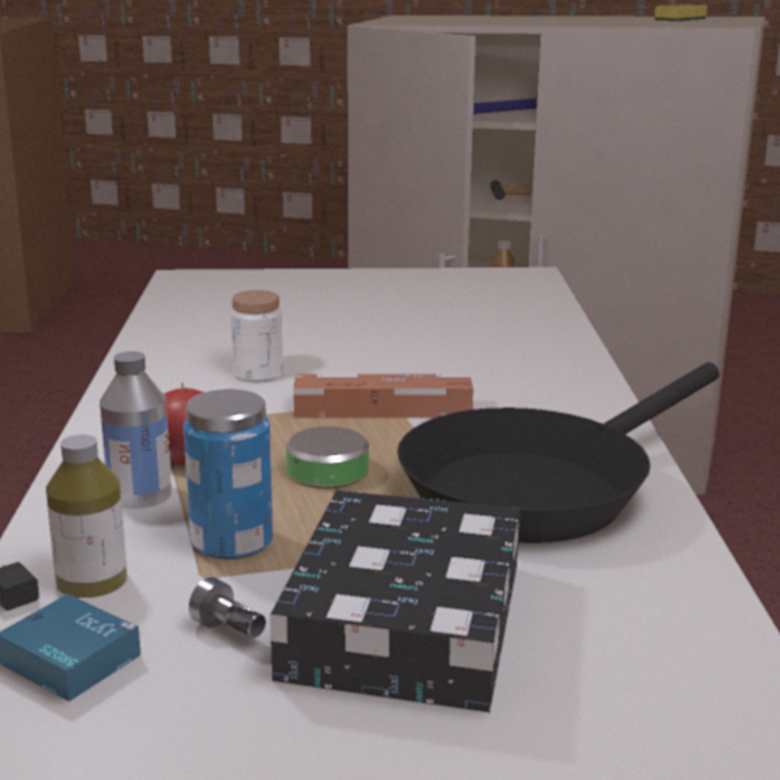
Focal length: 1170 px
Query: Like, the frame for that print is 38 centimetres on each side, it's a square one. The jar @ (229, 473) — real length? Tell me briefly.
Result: It comes to about 14.9 centimetres.
